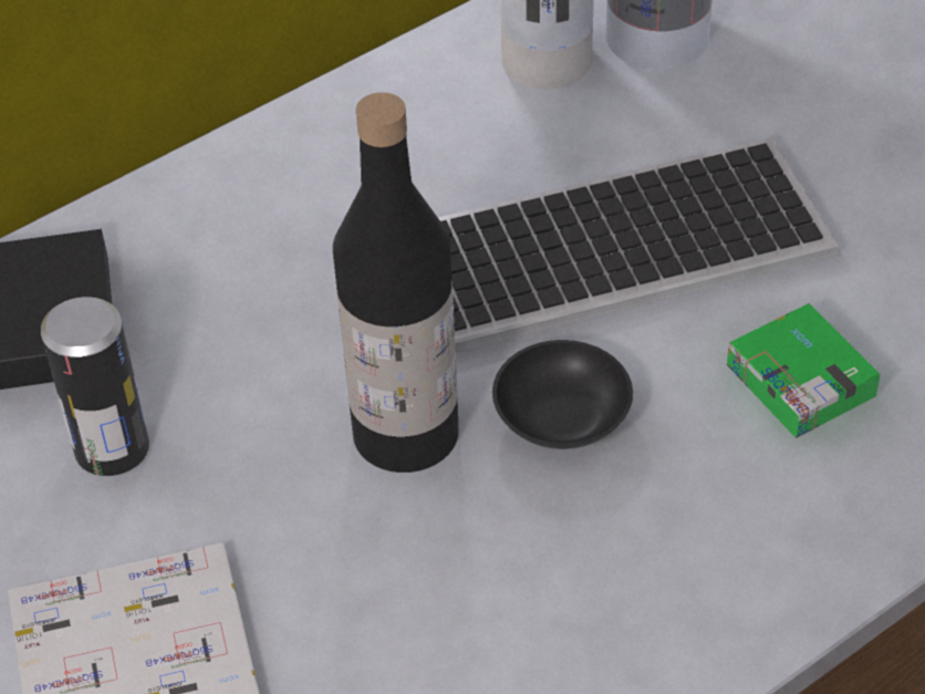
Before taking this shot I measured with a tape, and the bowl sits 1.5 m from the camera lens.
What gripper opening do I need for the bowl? About 0.1 m
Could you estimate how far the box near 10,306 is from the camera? About 1.52 m
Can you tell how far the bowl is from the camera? 1.5 m
